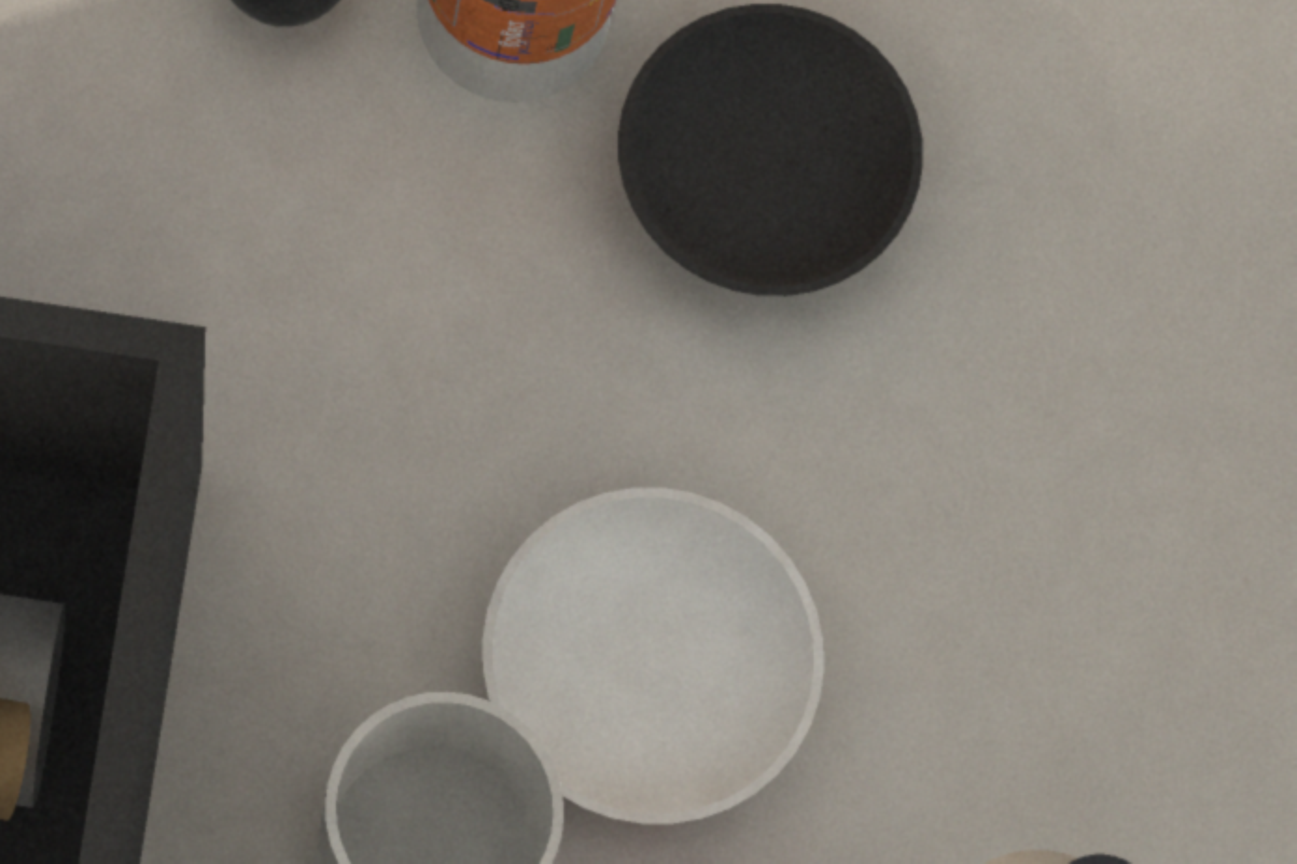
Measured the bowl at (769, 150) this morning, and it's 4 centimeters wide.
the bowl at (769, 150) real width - 4 centimeters
